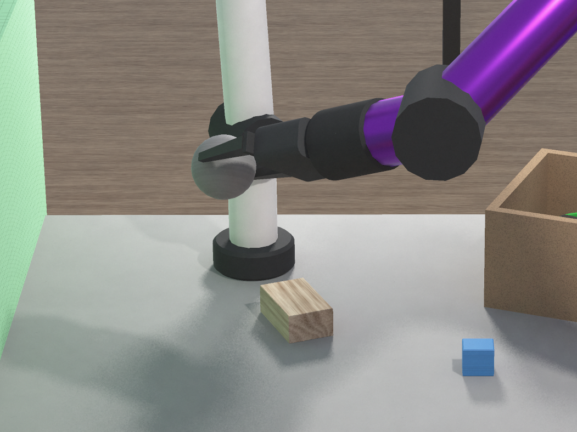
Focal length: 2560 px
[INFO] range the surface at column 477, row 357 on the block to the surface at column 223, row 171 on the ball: 0.36 meters.
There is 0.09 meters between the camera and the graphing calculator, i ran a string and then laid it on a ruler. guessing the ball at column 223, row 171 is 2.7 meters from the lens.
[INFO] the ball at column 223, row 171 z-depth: 2.59 meters.
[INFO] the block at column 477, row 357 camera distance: 2.74 meters.
